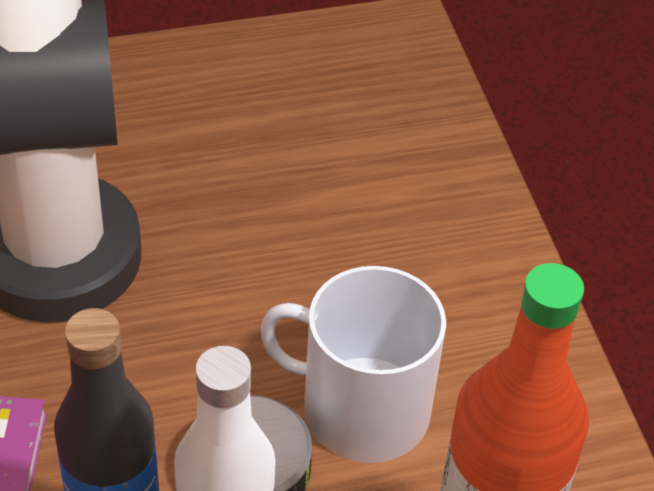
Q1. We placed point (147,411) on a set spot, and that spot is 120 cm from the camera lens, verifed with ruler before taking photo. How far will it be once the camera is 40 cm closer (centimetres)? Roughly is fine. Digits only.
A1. 80

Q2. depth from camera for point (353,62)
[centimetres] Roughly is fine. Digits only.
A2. 178

